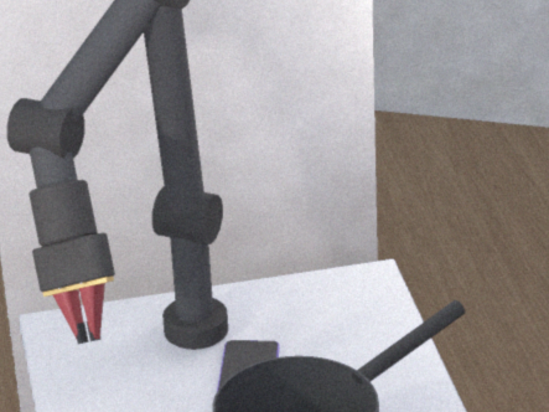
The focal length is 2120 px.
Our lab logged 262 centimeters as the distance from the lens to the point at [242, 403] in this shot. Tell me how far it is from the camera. 262 centimeters
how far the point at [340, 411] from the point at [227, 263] 54 centimeters
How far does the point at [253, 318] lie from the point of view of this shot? 290 centimeters
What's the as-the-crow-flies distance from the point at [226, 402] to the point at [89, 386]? 26 centimeters
